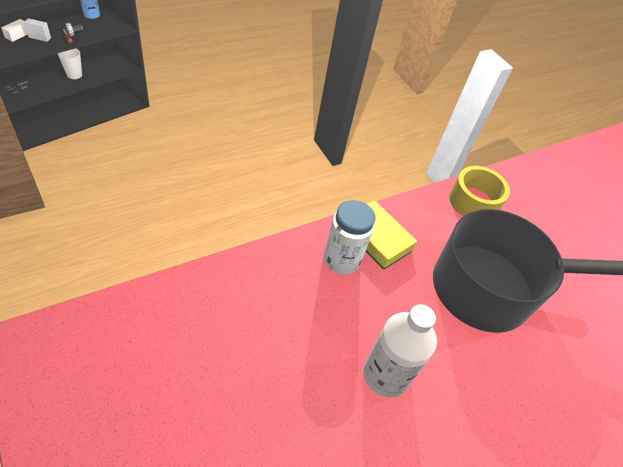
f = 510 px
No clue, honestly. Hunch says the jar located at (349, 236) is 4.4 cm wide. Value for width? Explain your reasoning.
Depth ~ 74.4 cm
Edges: (330, 231), (368, 243)
Apparent span = sqrt((368 - 330)**2 + (243 - 231)**2) = 40 px
True span = depth * apparent span / focal length = 74.4 * 40 / 510 = 5.8 cm
